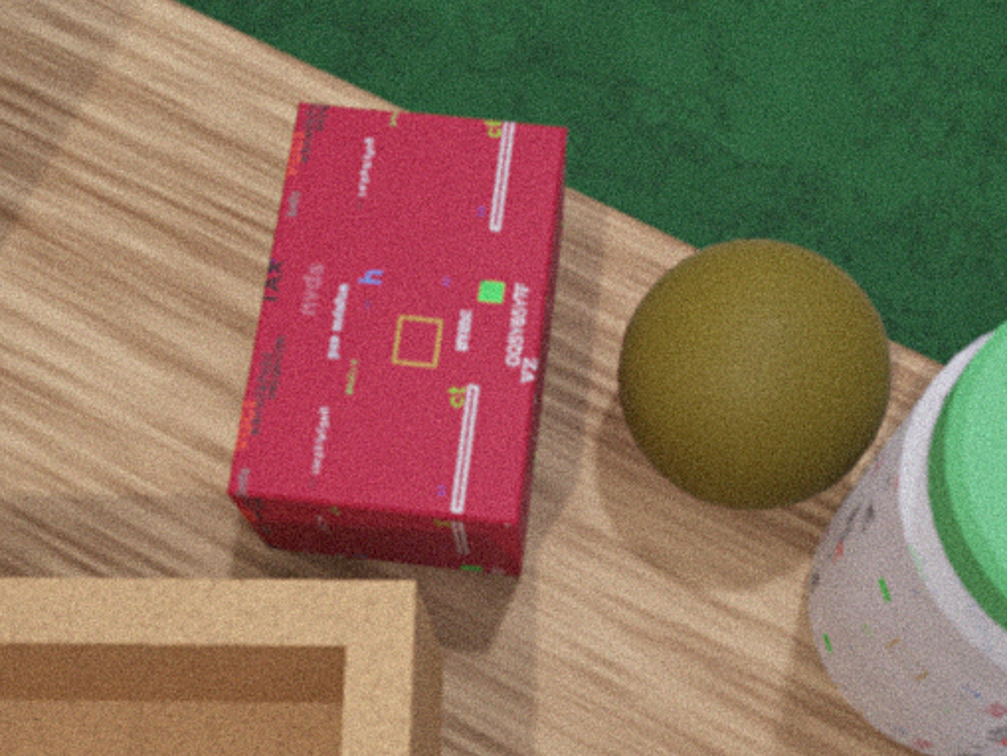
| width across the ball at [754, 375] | 54 mm |
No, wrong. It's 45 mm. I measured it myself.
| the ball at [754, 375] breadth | 45 mm |
